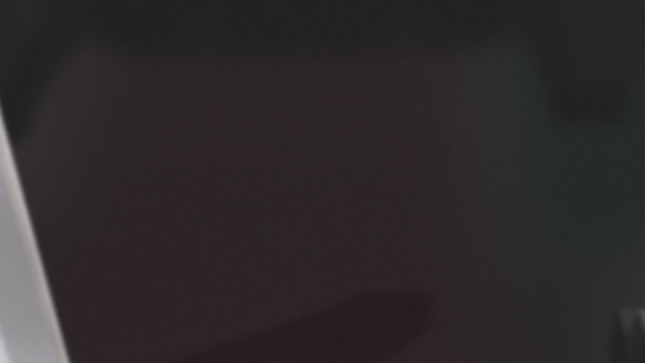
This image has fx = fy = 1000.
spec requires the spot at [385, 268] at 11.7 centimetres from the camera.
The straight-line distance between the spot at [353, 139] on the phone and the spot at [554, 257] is 3 centimetres.
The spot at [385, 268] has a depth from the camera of 11.8 centimetres.
